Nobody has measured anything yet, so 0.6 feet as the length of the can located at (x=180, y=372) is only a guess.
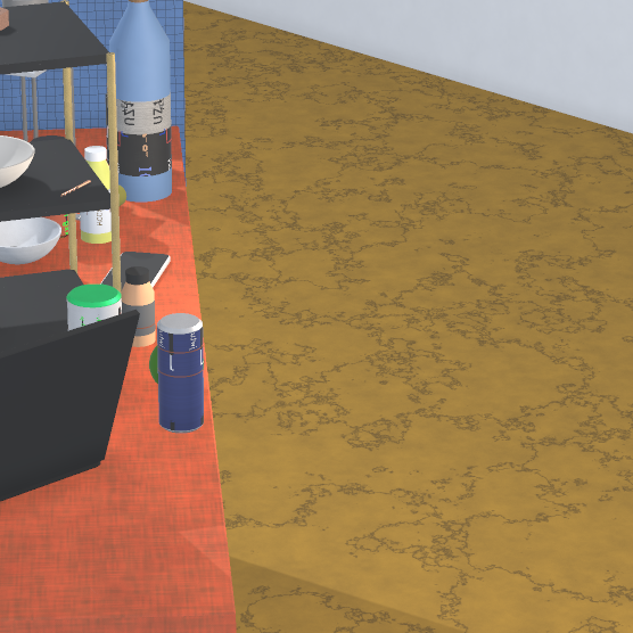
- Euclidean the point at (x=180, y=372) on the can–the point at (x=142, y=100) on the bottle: 2.5 feet
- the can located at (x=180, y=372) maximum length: 0.5 feet
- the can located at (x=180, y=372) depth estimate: 8.9 feet
